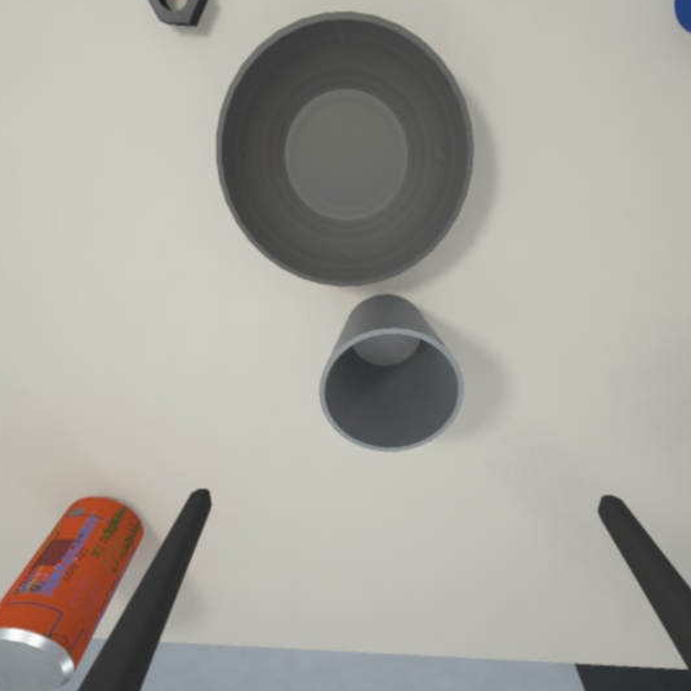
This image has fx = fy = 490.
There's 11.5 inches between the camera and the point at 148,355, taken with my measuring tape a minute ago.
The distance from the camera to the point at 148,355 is 11.5 inches.
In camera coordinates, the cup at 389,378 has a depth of 10.9 inches.
